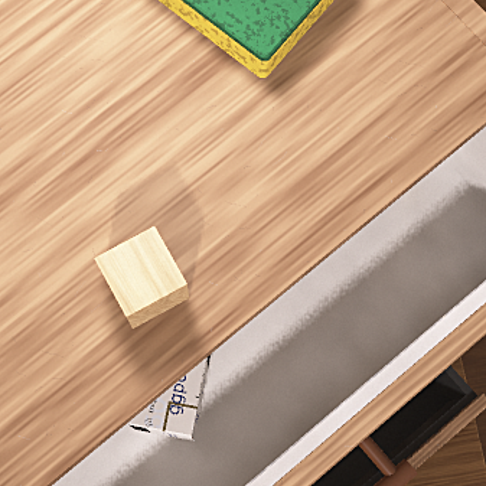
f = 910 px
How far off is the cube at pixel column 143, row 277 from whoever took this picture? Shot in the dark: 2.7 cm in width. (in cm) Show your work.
True span ≈ 3.2 cm
Endpoints: (114, 292), (174, 260)
Span in the image = √((174 − 114)² + (292 − 260)²) = 68 px
Distance from the camera = focal length × true span ÷ span in the image = 910 × 3.2 ÷ 68 = 42.8 cm
